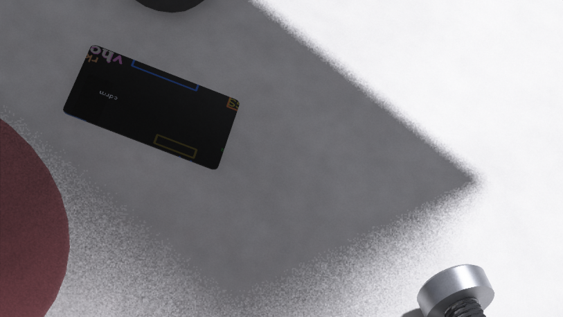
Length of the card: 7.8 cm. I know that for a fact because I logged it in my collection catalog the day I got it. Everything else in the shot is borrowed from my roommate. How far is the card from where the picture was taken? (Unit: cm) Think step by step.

True size = 7.8 cm (from the question)
Endpoints: (77, 78), (228, 136)
Apparent size = √((228 - 77)² + (136 - 78)²) = 162 px
Focal length ≈ 1570 px
Depth = focal length · true size / apparent size = 1570 · 7.8 / 162 = 75.6 cm
